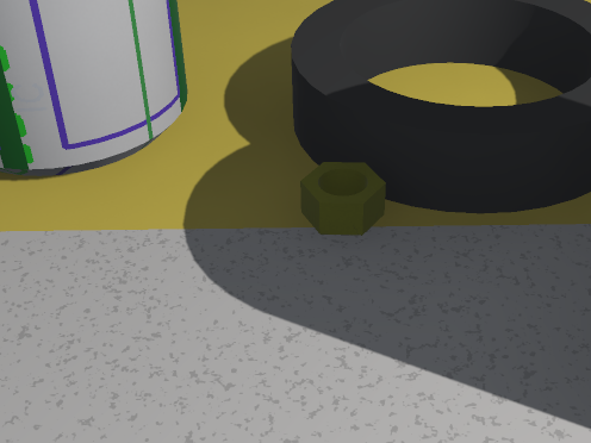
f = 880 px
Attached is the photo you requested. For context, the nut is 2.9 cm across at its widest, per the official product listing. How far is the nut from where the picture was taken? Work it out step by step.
Actual size ≈ 2.9 cm (given)
Opposite edges: (300, 198), (384, 198)
Size in pixels = 384 − 300 = 84 px
Distance from the camera = focal length × actual size ÷ size in pixels = 880 × 2.9 ÷ 84 = 30.4 cm
